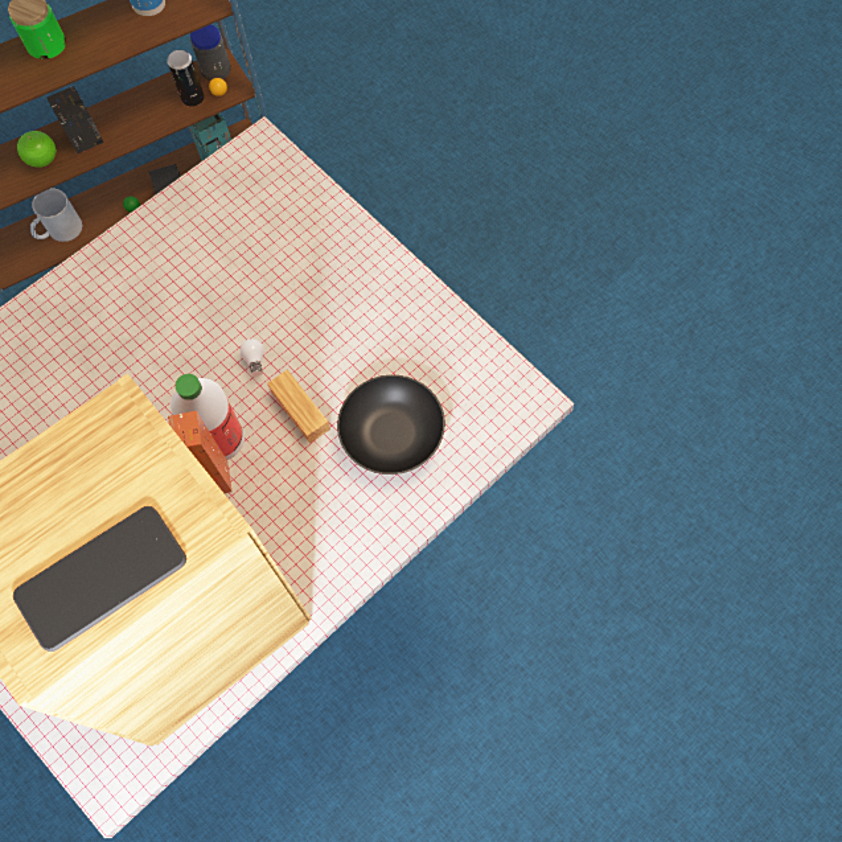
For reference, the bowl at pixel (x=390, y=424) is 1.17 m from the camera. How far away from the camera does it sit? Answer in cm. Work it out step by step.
Distance from the camera: about 117.0 cm, as given
No estimate is needed, so the answer is 117.0 cm.
